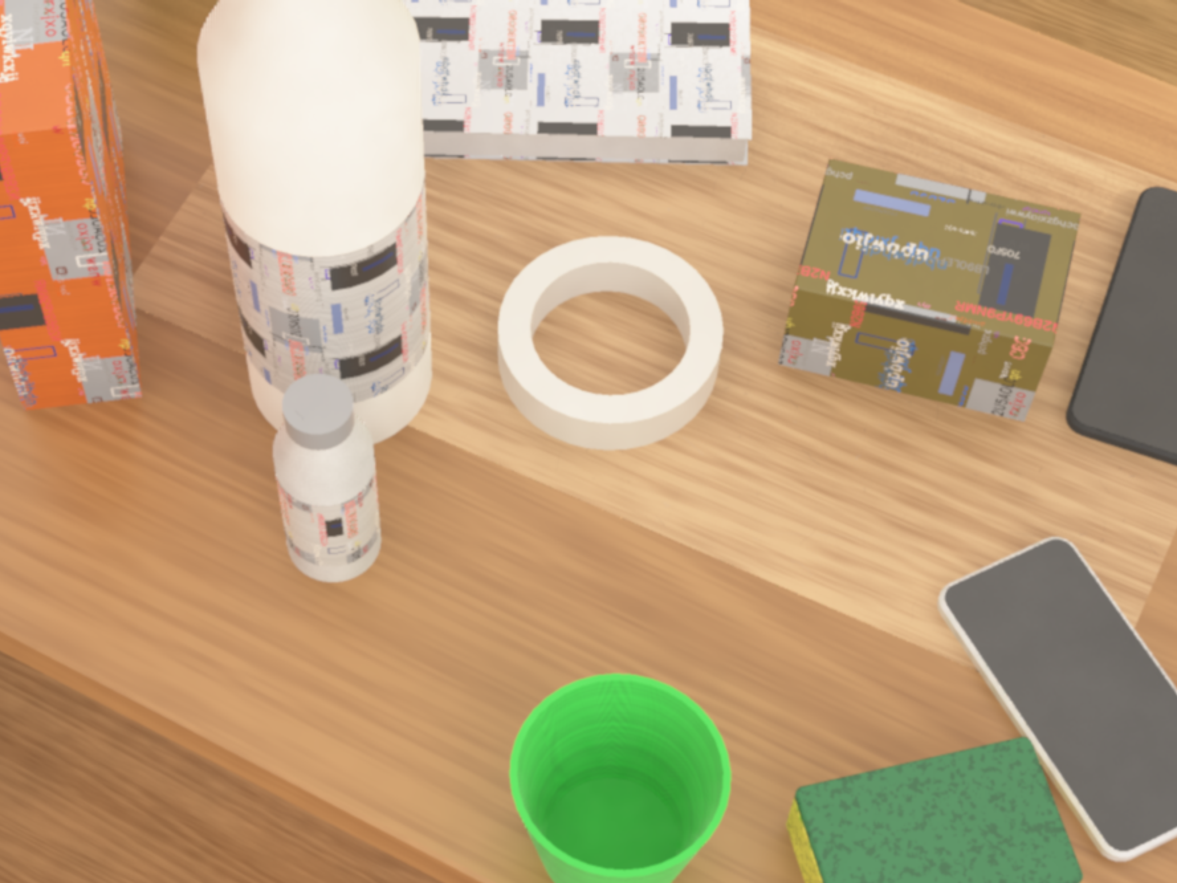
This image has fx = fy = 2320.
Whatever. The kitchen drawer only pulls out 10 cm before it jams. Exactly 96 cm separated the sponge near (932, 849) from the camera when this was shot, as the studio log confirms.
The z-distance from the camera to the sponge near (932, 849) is 96 cm.
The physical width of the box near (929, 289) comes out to 12 cm.
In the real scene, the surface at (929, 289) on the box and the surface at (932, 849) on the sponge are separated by 26 cm, point to point.
